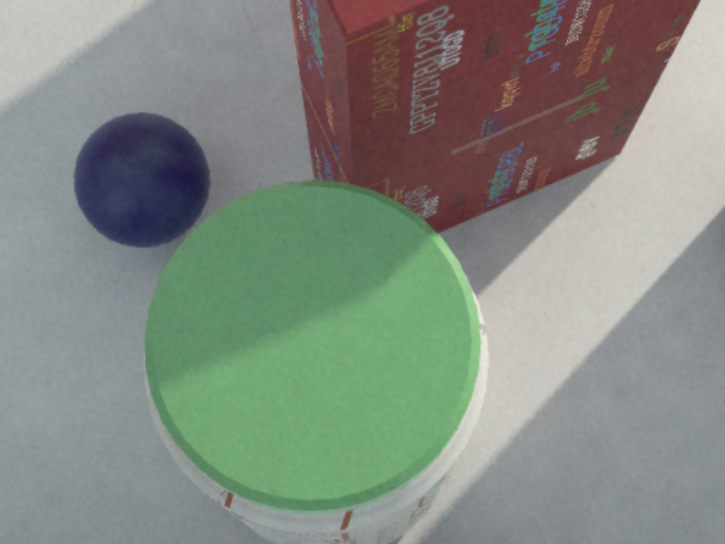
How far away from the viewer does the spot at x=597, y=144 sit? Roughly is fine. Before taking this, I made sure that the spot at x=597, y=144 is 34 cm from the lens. 34 cm
